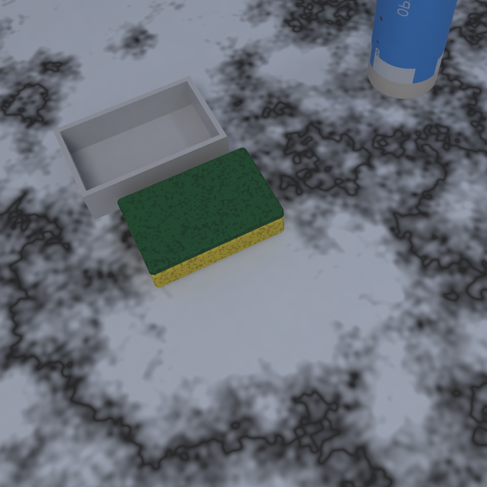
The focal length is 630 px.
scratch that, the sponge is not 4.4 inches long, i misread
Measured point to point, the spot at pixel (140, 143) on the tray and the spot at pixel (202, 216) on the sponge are 3.6 inches apart.
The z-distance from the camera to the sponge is 15.1 inches.
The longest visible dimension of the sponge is 3.5 inches.
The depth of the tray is 17.3 inches.
